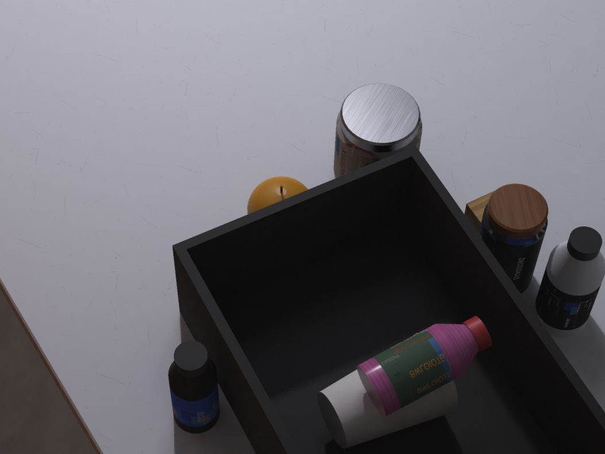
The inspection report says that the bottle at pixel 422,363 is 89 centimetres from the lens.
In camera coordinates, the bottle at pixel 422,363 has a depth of 89 centimetres.
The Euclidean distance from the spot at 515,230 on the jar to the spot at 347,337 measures 15.1 centimetres.
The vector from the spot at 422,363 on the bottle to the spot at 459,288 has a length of 13.3 centimetres.
